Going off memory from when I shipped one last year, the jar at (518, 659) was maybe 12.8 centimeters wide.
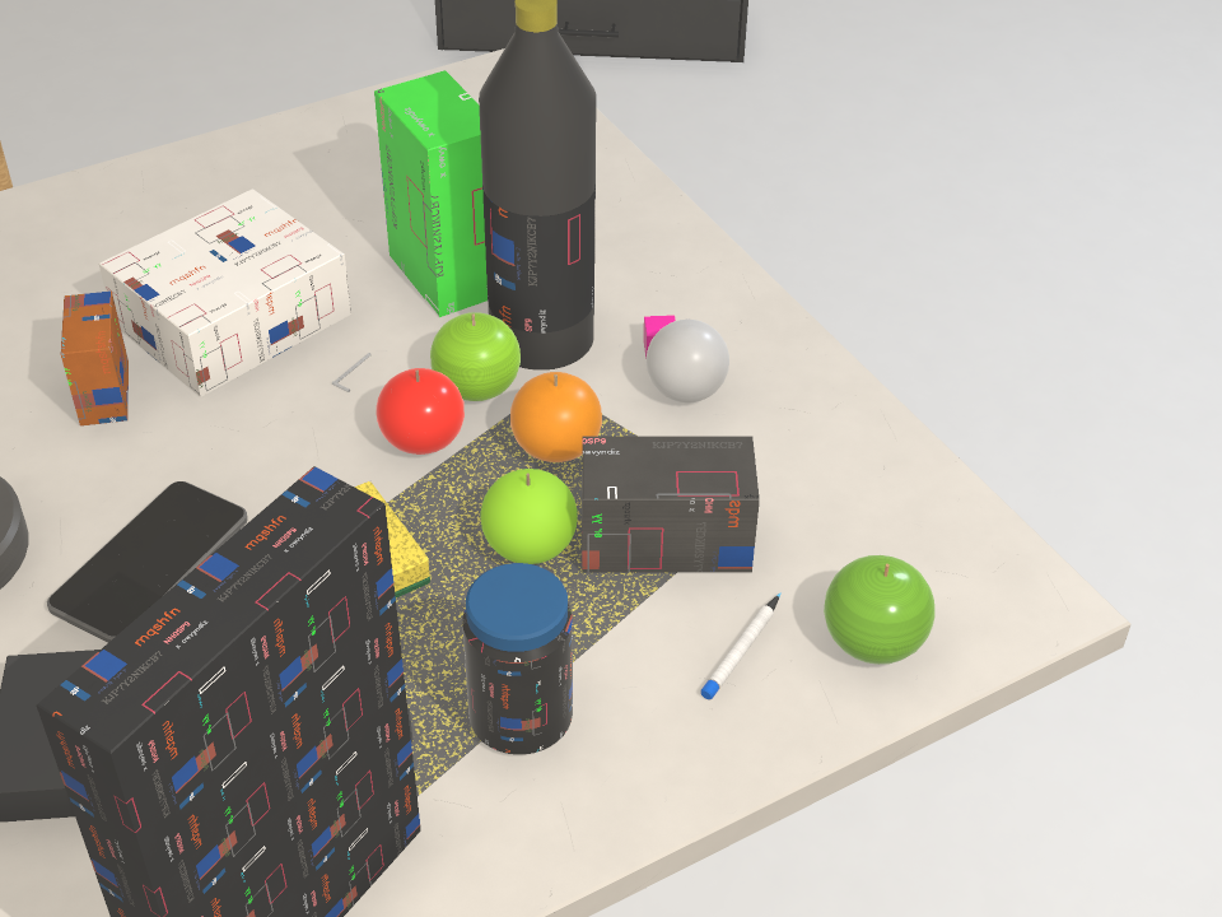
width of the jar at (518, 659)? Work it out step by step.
Depth ≈ 108.2 cm
Edge pixels: (465, 659), (572, 659)
Size in the image = 572 − 465 = 107 px
Focal length ≈ 1710 px
Actual size = depth × size in the image ÷ focal length = 108.2 × 107 ÷ 1710 = 6.8 cm
